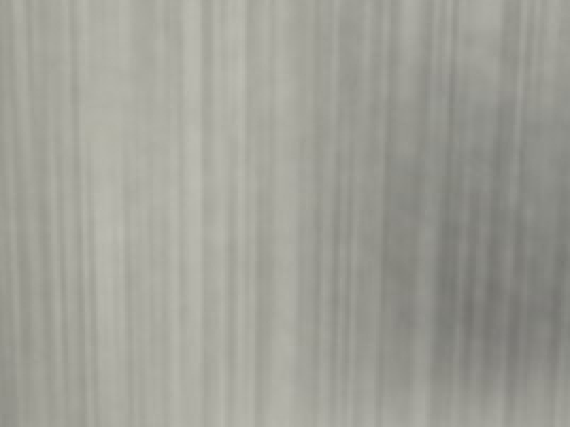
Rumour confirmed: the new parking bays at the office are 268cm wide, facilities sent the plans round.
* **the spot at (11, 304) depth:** 14cm
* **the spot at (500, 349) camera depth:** 13cm
